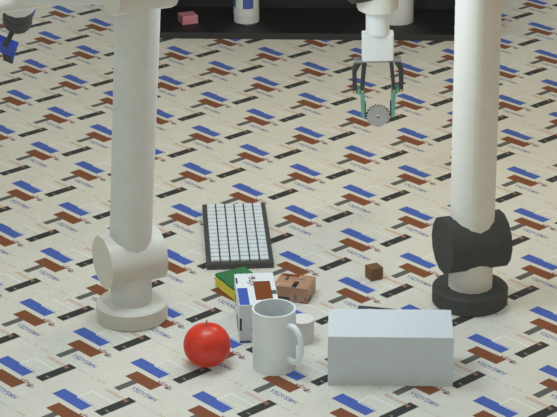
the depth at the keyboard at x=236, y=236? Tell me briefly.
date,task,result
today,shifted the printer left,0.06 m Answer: The depth is 3.87 m.
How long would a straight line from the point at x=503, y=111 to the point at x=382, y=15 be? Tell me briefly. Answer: Approximately 0.8 m.
